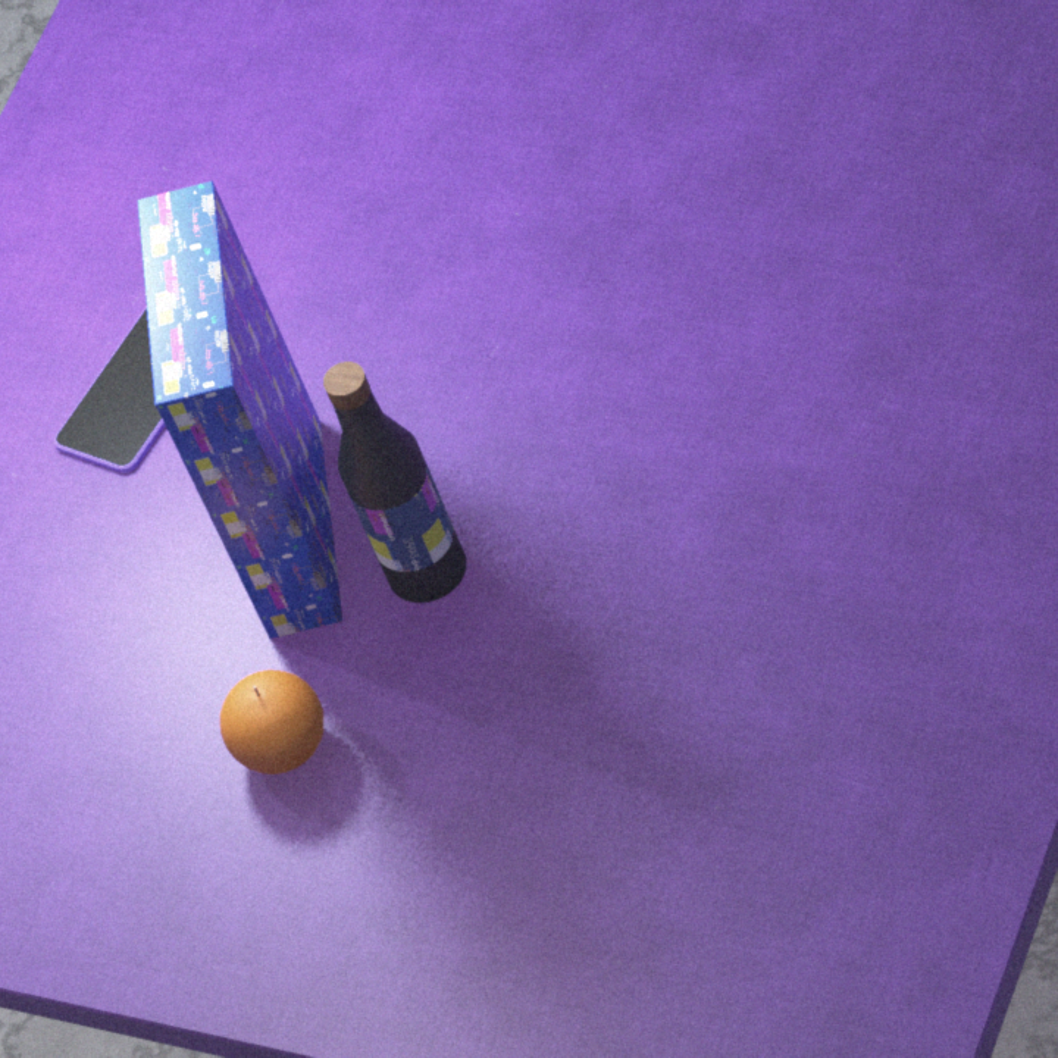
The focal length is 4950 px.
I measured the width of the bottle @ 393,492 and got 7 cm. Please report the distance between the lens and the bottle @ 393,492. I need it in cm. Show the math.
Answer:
Real size ≈ 7.0 cm, as given
Edges: (350, 498), (426, 464)
Size in the image = √((426 - 350)² + (498 - 464)²) = 83 px
Depth = focal length · real size / size in the image = 4950 · 7.0 / 83 = 417.5 cm
